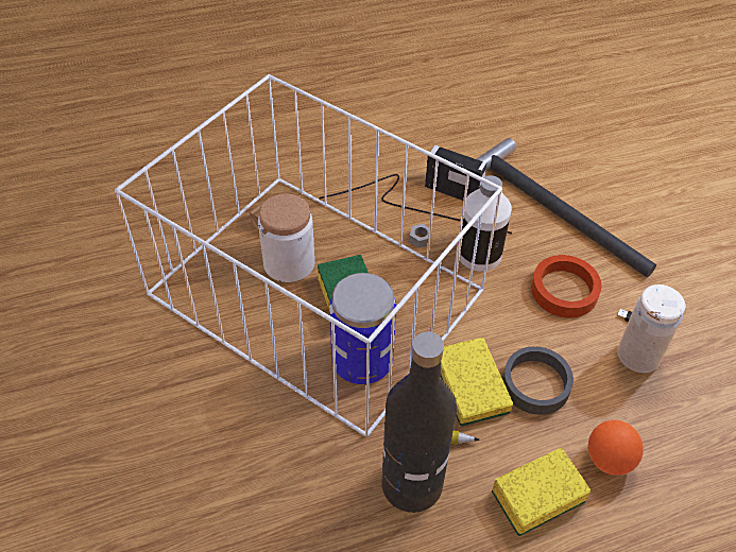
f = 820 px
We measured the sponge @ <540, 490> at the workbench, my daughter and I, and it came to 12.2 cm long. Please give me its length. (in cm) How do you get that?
True size ≈ 12.2 cm (given)
So the length is 12.2 cm.
